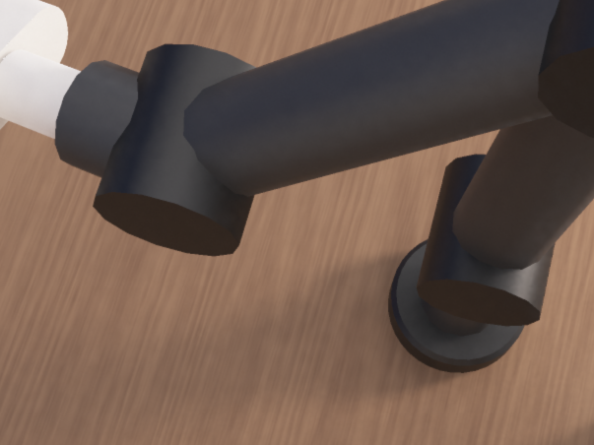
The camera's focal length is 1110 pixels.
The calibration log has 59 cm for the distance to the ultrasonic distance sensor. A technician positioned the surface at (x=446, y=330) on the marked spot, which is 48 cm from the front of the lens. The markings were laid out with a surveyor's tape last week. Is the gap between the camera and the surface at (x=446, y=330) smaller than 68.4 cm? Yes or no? yes
